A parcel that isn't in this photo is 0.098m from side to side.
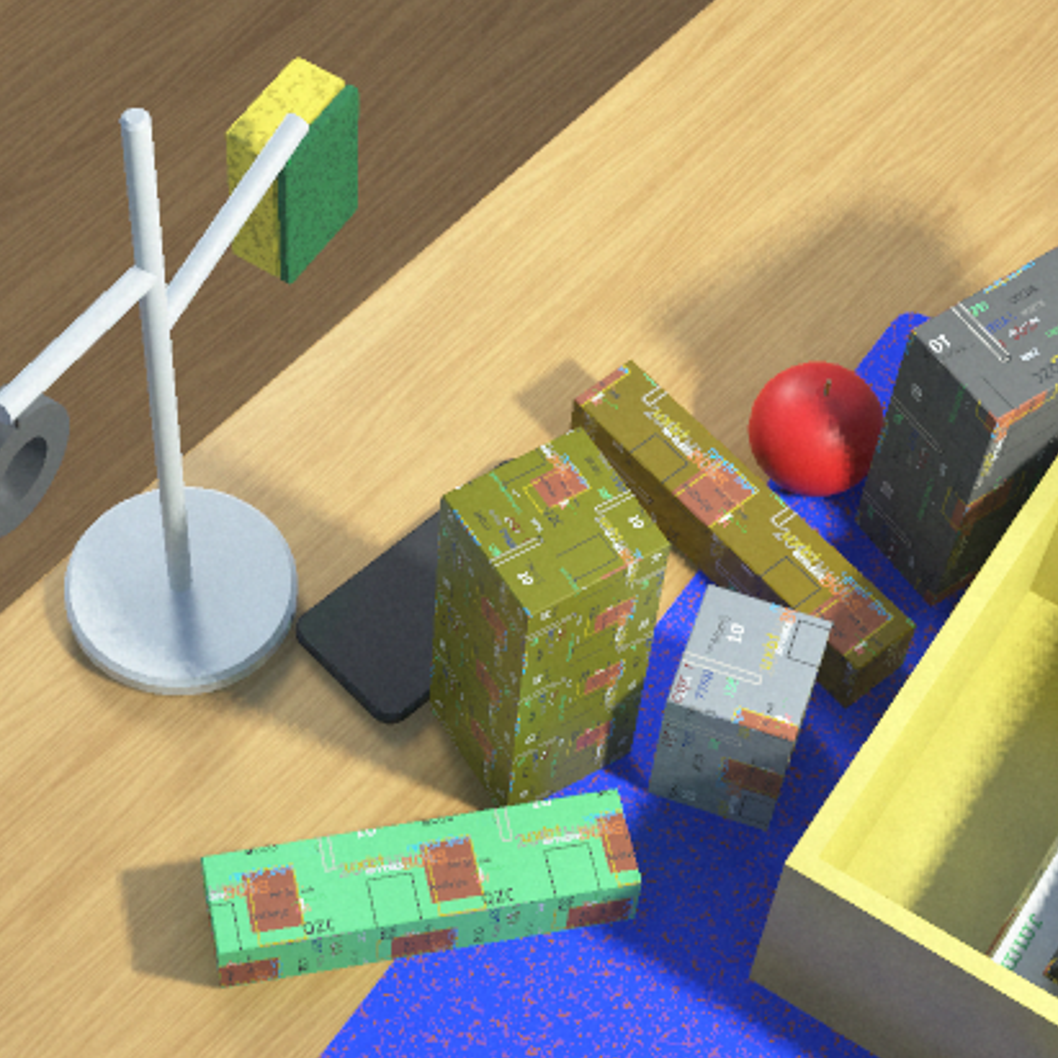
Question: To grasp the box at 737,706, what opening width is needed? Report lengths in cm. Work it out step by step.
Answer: Depth ≈ 121.4 cm
Edge pixels: (673, 687), (798, 726)
Size in pixels = √((798 - 673)² + (726 - 687)²) = 131 px
Focal length ≈ 2780 px
True size = depth · size in pixels / focal length = 121.4 · 131 / 2780 = 5.7 cm
